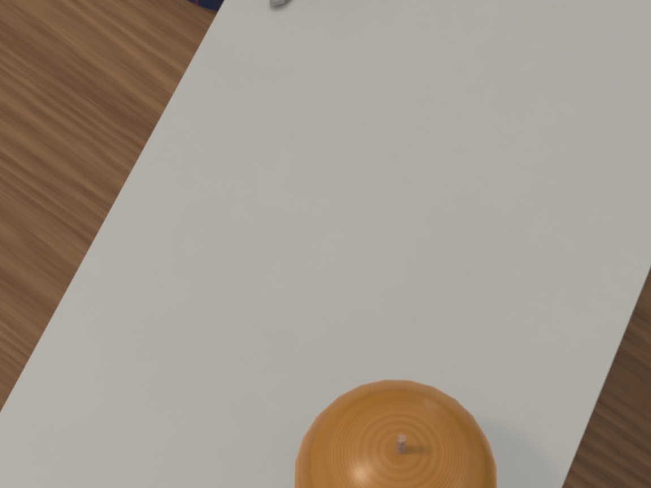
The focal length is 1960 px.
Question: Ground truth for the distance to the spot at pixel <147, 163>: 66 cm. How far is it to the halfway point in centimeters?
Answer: 33

